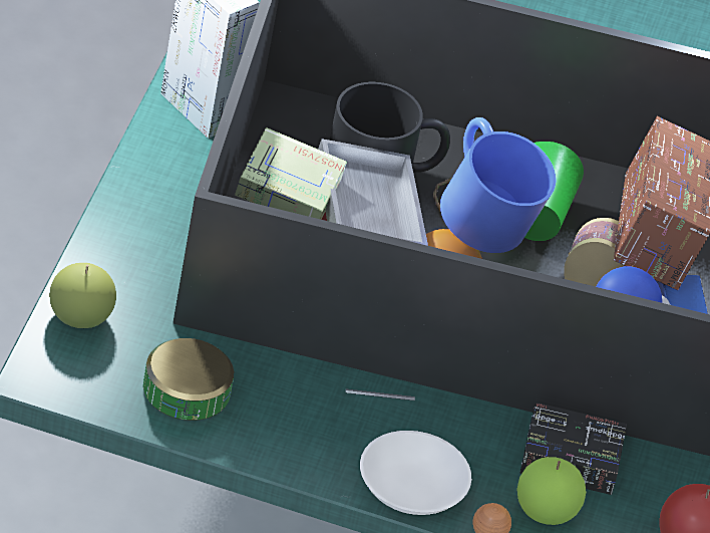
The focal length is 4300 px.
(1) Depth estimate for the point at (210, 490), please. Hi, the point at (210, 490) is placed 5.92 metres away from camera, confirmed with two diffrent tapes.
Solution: 5.92 metres
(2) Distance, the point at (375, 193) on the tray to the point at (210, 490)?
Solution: approximately 1.01 metres
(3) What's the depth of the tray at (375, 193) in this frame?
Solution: approximately 5.02 metres
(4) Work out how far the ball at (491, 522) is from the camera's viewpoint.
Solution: approximately 4.74 metres
